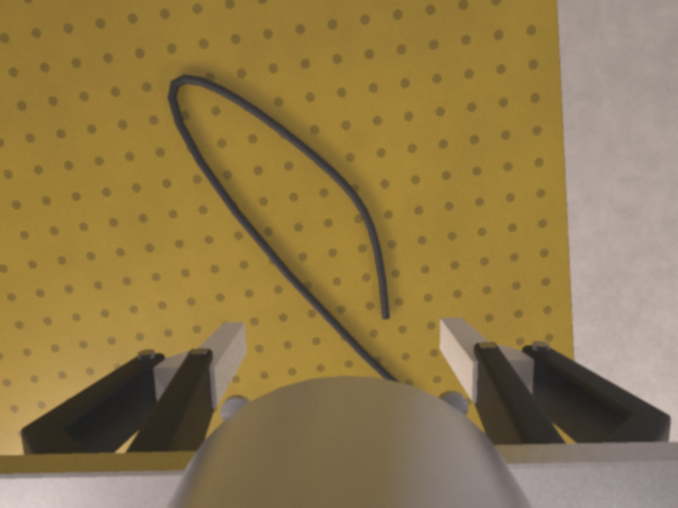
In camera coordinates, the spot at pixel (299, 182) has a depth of 10.6 inches.
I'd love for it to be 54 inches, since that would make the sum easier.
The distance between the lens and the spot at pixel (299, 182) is 10.6 inches.
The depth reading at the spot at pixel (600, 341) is 38.3 inches.
